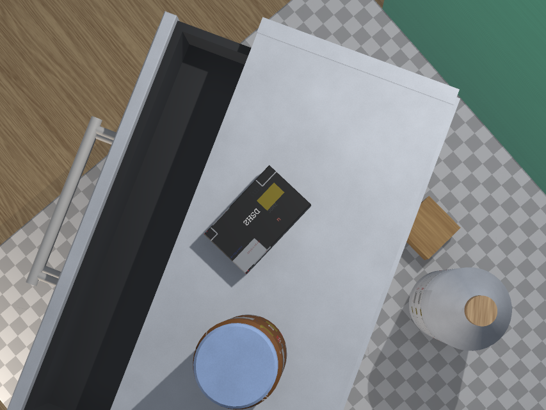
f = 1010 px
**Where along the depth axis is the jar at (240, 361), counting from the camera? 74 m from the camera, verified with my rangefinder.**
About 74.2 cm, going by the photo. Is 74 m a typo?

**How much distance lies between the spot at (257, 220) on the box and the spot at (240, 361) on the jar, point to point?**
16.4 cm

